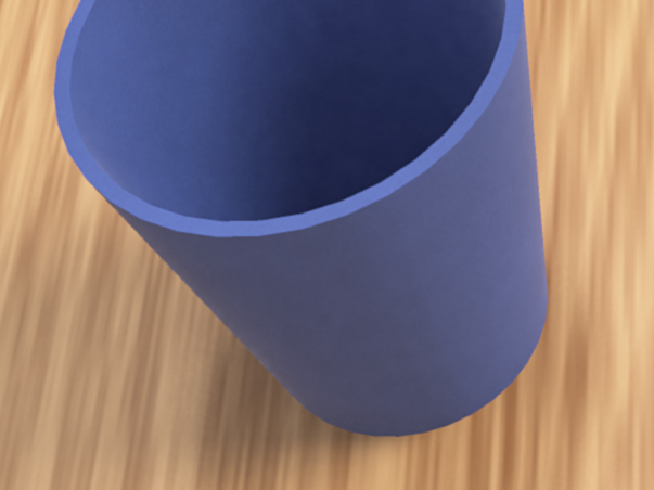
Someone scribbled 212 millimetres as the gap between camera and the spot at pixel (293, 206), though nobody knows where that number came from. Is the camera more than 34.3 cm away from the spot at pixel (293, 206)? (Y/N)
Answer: Y.
